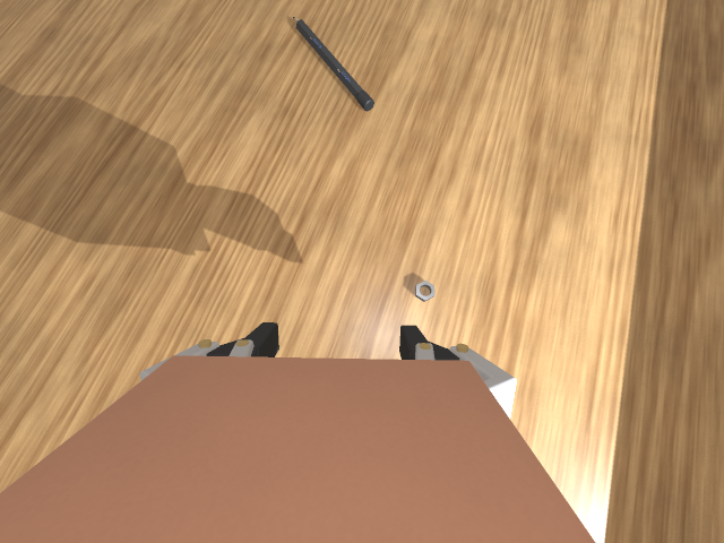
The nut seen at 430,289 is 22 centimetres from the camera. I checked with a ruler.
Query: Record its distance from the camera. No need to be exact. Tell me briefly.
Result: The depth is 22 centimetres.
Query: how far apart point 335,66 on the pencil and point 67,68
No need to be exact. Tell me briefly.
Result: 32 centimetres
